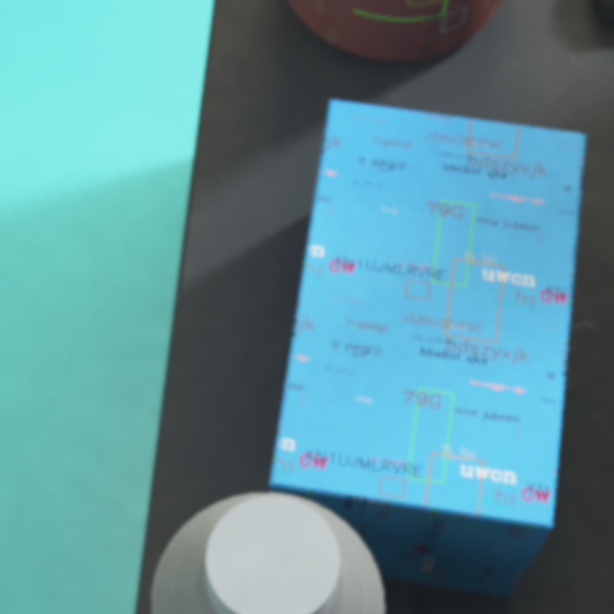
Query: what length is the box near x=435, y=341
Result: 13.4 centimeters
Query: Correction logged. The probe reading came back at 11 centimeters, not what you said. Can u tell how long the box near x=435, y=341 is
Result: 11 centimeters
